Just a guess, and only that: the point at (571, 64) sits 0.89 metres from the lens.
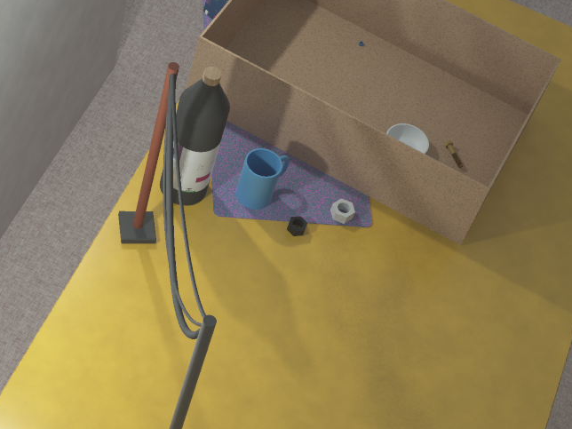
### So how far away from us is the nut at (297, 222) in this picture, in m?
around 2.71 metres

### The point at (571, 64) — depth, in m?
around 3.14 metres

